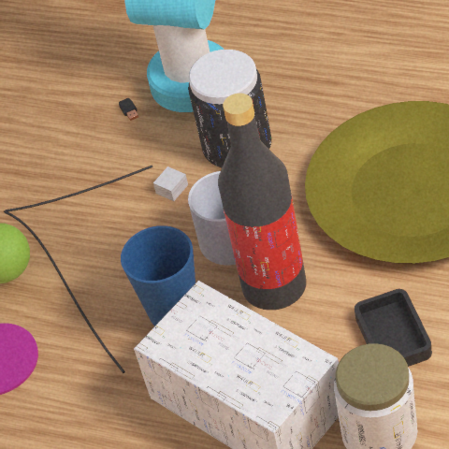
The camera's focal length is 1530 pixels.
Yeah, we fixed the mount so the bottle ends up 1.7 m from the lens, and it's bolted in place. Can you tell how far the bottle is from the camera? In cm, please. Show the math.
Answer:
Depth = 170.0 cm, as given
No estimate is needed, so the answer is 170.0 cm.
